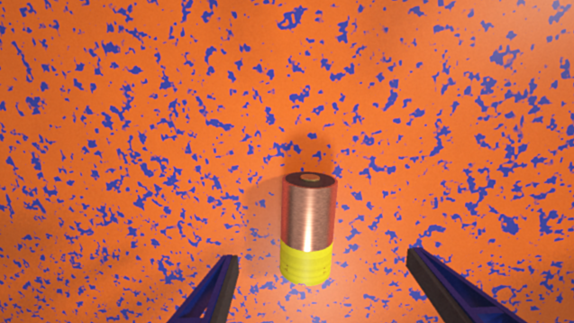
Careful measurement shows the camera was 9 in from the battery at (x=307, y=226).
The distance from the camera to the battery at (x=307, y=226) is 9 in.
